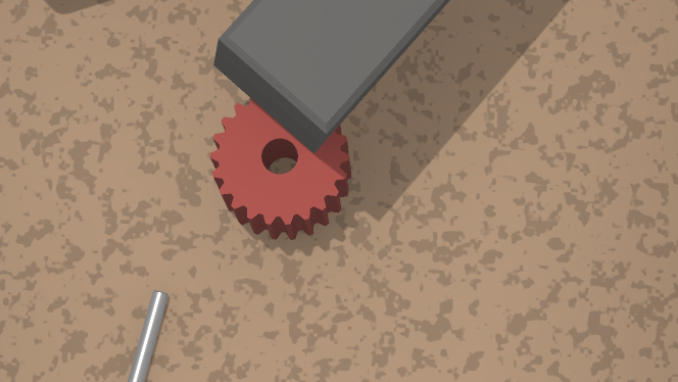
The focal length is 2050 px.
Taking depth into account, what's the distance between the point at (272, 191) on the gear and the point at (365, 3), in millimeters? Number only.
43
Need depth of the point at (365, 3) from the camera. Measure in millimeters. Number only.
346
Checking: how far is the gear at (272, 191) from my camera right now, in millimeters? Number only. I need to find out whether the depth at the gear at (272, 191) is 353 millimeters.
371
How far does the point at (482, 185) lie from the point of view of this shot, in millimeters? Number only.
389
